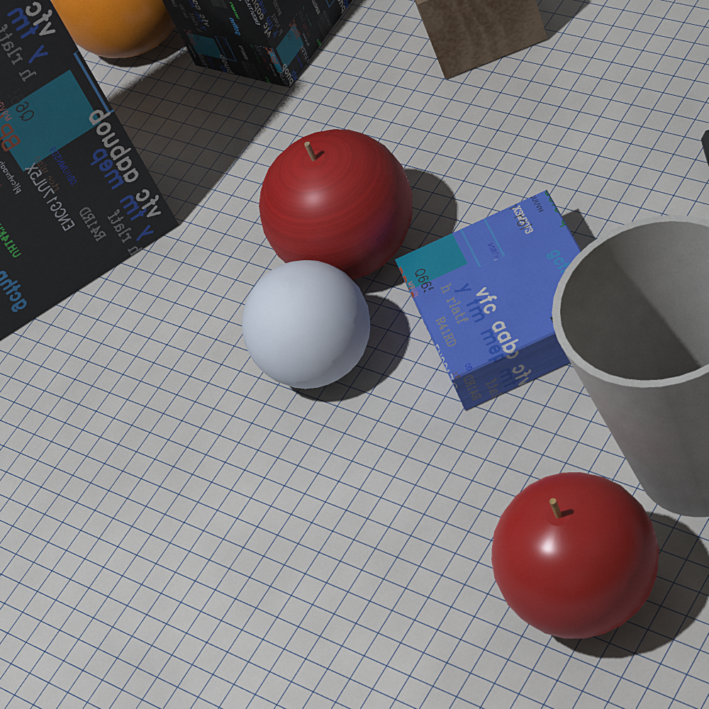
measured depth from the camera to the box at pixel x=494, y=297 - 82.2 centimeters
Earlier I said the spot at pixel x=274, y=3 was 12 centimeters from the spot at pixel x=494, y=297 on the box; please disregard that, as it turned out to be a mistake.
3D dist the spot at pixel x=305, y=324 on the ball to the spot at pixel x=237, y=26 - 21.1 centimeters
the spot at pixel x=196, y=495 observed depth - 83.7 centimeters
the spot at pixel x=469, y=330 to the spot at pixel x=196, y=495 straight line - 14.1 centimeters
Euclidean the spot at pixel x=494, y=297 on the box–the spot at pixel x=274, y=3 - 21.9 centimeters
